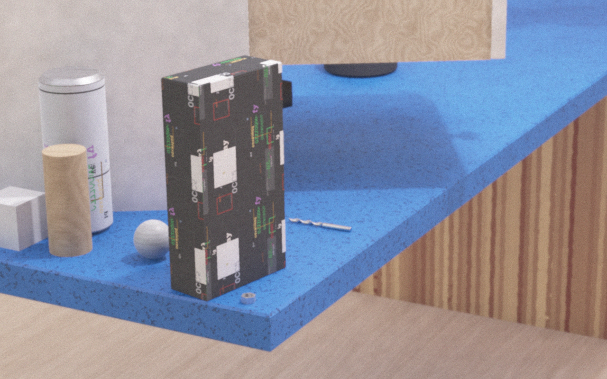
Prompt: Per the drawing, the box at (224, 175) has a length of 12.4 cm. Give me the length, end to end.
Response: 12.4 cm

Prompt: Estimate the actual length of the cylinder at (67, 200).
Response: 6.6 cm

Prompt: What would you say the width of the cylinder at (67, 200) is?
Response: 2.5 cm

